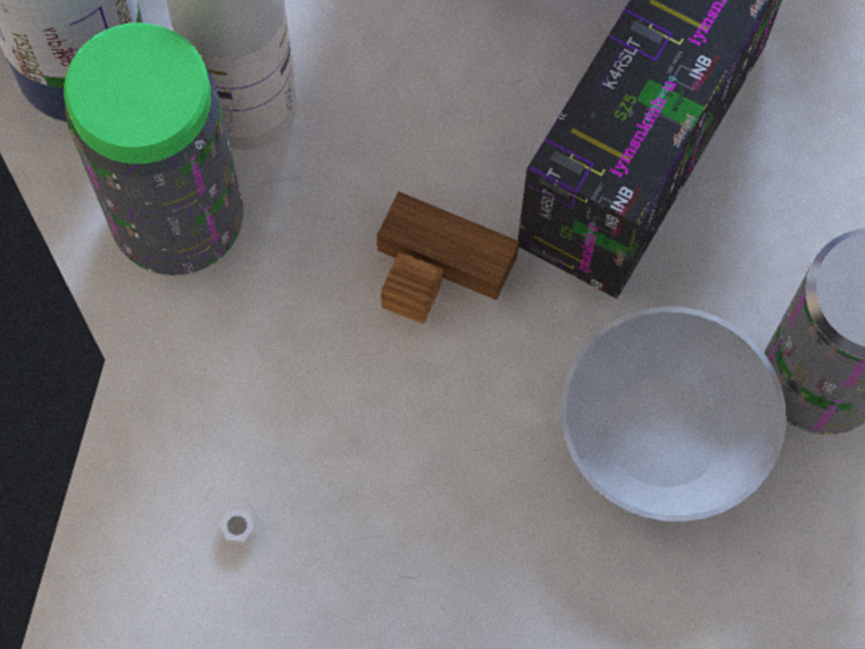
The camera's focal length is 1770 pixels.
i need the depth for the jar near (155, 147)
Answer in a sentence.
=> It's about 811 millimetres away.
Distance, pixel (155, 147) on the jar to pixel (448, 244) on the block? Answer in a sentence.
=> The distance is about 184 millimetres.
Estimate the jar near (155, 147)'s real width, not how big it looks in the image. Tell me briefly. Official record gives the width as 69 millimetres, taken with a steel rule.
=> 69 millimetres wide.
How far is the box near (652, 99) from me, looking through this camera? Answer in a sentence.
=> It's 877 millimetres away.
